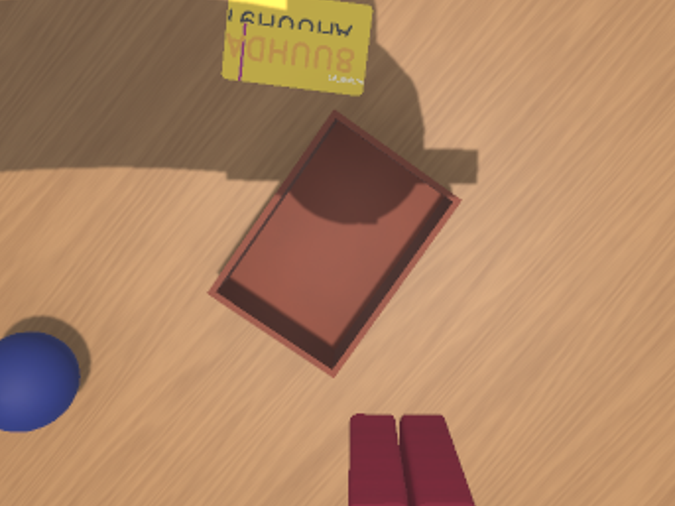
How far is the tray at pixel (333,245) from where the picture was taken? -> 39.5 centimetres
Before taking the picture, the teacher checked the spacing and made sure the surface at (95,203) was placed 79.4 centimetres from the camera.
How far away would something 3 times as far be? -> 238.2 centimetres
